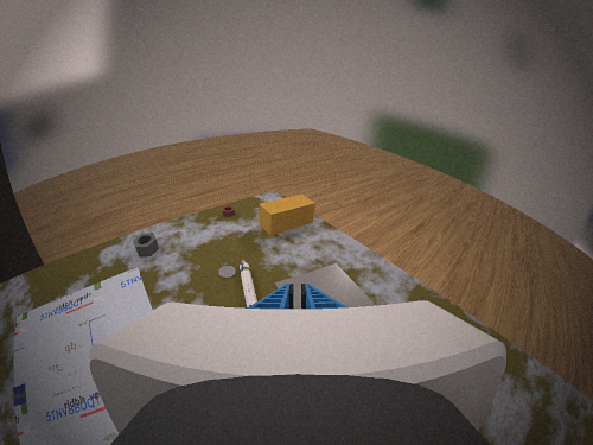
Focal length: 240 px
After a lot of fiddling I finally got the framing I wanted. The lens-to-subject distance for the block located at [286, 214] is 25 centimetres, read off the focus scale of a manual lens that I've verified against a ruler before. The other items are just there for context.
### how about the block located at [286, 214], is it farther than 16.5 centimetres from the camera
Yep.

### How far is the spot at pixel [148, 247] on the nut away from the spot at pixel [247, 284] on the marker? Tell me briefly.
Straight line: 11 centimetres.

